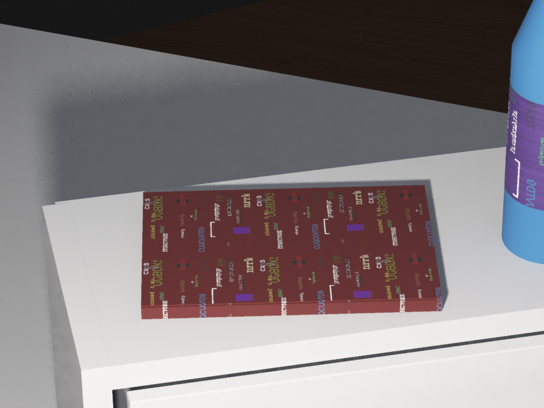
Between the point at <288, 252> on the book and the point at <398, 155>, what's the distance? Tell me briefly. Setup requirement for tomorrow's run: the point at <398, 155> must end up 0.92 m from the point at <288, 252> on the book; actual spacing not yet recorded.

About 0.66 m.

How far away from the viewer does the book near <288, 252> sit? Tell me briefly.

Looks like 1.5 m.

